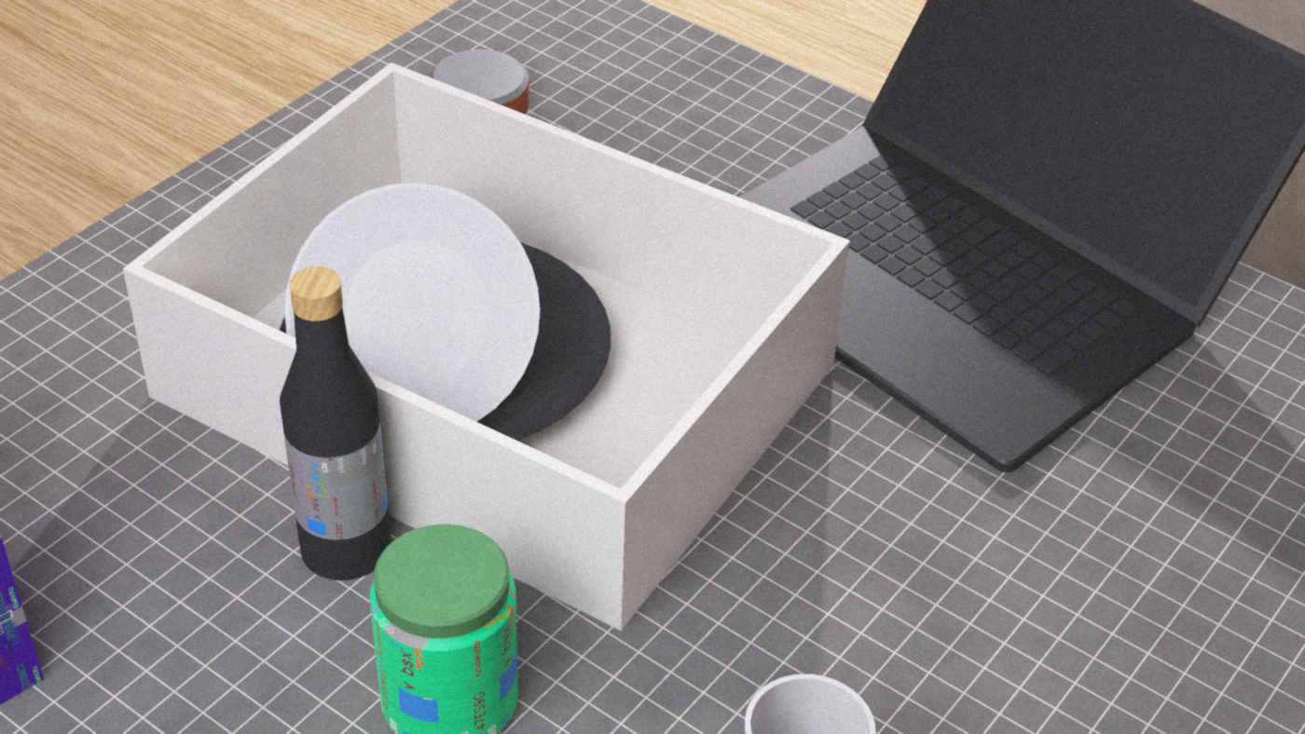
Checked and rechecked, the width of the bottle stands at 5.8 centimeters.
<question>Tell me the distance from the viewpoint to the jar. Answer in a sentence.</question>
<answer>The depth is 107.8 centimeters.</answer>
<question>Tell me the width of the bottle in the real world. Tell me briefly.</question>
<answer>5.8 centimeters wide.</answer>
